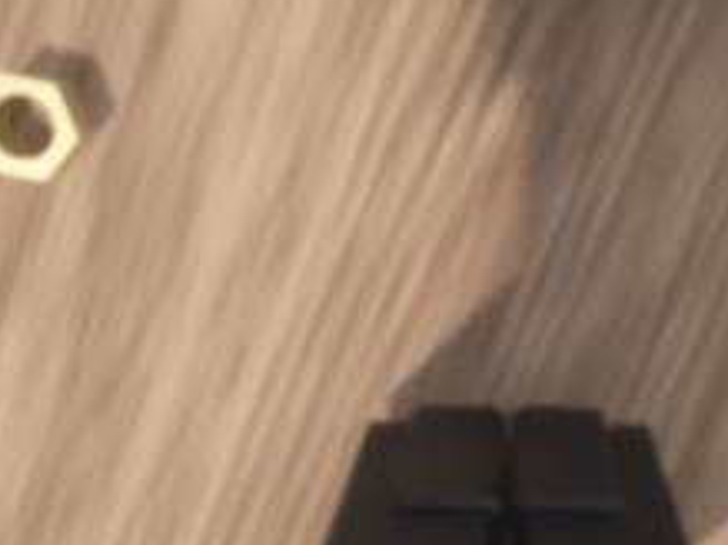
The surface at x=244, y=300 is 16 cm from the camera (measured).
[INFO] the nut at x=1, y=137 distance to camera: 15.5 cm
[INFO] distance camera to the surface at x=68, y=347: 16.5 cm
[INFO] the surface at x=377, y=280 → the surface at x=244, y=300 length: 2 cm
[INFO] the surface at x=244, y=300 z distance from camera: 16 cm
